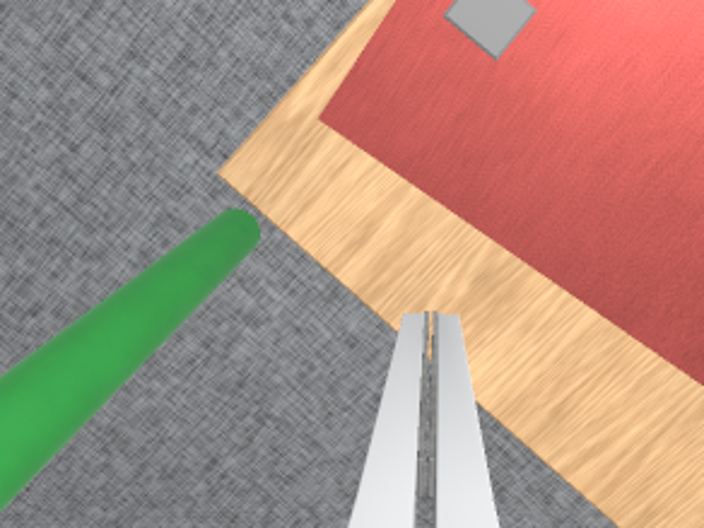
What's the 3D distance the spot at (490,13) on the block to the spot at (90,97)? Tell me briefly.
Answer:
About 107.1 cm.
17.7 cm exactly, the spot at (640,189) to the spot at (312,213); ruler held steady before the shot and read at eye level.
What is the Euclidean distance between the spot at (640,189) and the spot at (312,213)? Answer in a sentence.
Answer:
No need to estimate: it's 17.7 cm.
